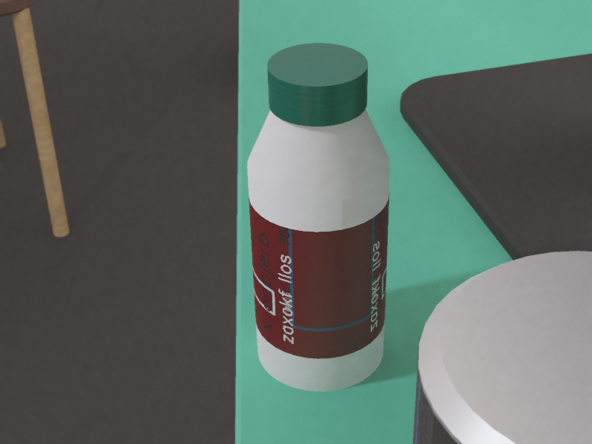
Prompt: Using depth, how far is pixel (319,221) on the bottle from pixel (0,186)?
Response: 69.8 in

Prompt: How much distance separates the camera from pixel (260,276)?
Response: 13.1 in

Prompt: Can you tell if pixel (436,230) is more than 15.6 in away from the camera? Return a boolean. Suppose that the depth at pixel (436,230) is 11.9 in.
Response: false

